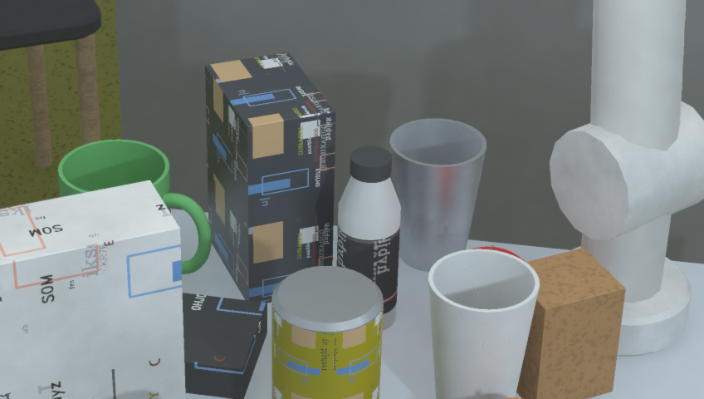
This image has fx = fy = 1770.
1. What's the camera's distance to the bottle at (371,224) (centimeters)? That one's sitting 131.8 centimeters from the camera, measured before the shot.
131.8
